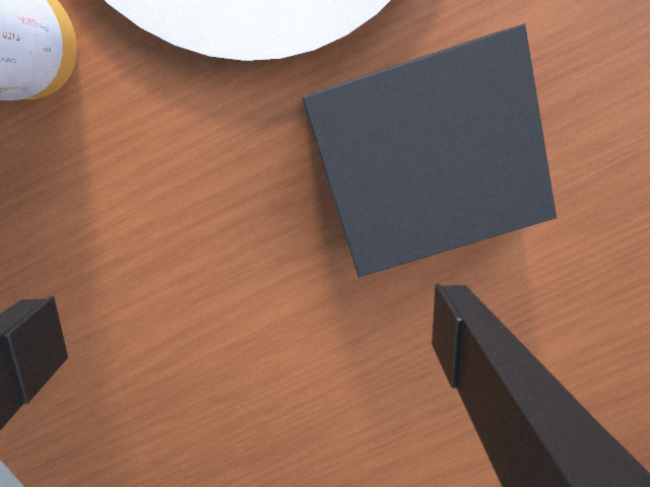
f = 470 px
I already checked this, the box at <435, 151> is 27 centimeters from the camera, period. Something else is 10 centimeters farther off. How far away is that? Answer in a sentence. Going by the figure you gave, it's 37 centimeters.
